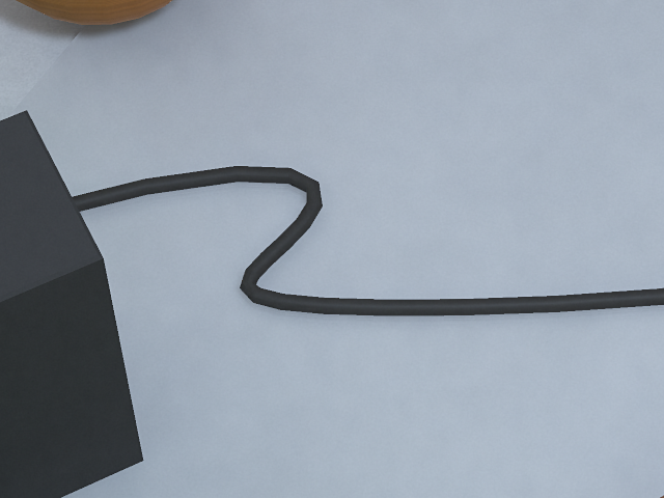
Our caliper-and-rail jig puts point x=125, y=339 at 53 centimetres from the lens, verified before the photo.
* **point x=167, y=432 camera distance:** 52 centimetres
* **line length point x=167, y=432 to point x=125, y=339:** 3 centimetres
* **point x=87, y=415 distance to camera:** 48 centimetres
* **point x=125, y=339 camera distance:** 53 centimetres
